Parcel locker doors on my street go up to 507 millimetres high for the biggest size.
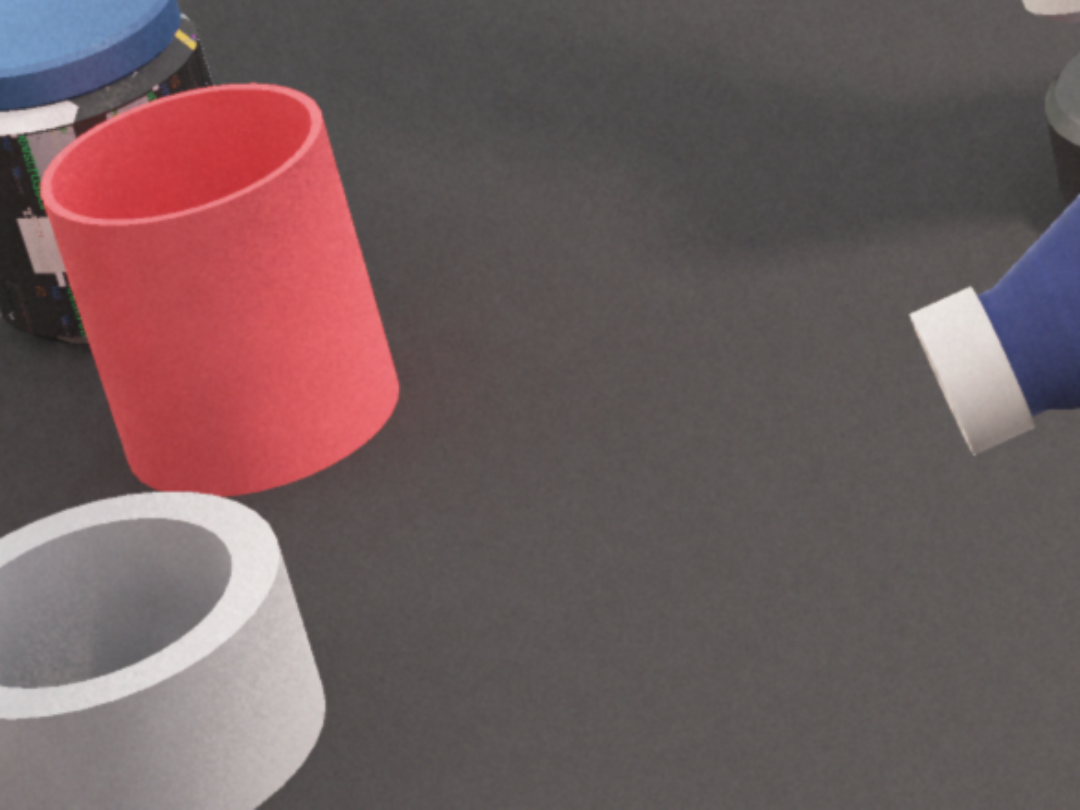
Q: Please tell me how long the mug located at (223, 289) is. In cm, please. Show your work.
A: Depth ≈ 114.3 cm
Edges: (162, 98), (287, 482)
Size in pixels = √((287 - 162)² + (482 - 98)²) = 404 px
Focal length ≈ 3830 px
Physical size = depth · size in pixels / focal length = 114.3 · 404 / 3830 = 12.1 cm
